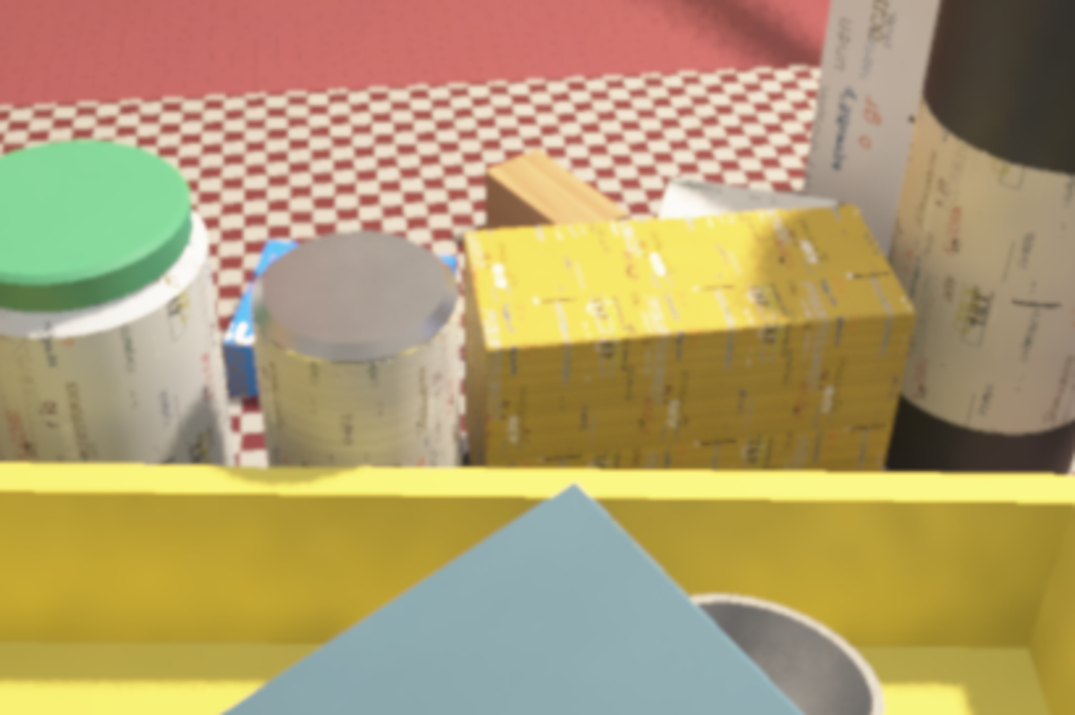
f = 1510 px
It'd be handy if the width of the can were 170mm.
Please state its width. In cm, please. The width across the can works out to 6.2 cm.
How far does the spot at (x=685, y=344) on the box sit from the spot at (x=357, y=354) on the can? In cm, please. Taking depth into account, the spot at (x=357, y=354) on the can and the spot at (x=685, y=344) on the box are 11.5 cm apart.
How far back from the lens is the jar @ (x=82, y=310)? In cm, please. The camera is separated from the jar @ (x=82, y=310) by 46.4 cm.
